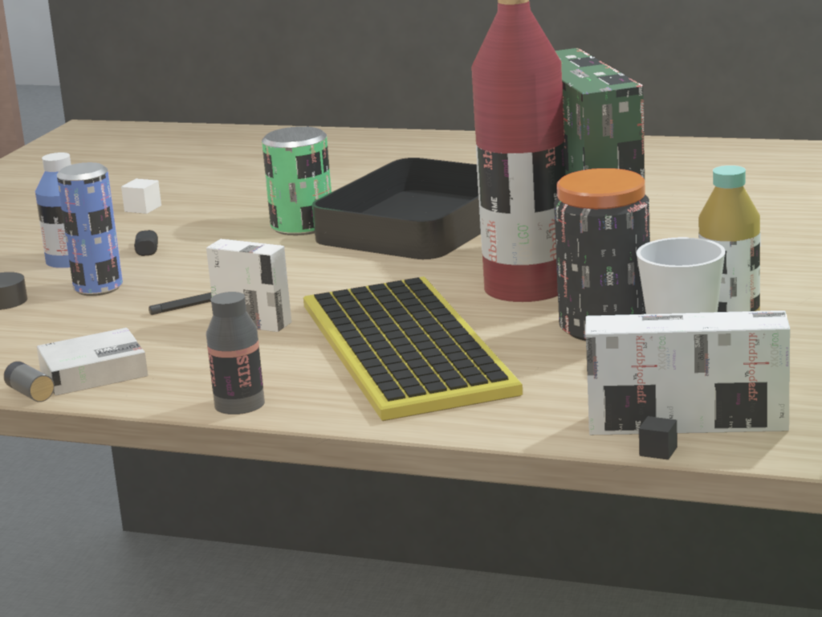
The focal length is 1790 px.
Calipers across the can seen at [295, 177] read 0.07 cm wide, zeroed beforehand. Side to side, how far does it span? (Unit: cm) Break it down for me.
0.07 cm can't be right, so I'll go by the picture.
Distance from the camera: about 203.1 cm
Endpoints: (266, 183), (330, 178)
Size in the image = sqrt((330 - 266)^2 + (183 - 178)^2) = 64 px
Physical size = distance from the camera * size in the image / focal length = 203.1 * 64 / 1790 = 7.3 cm
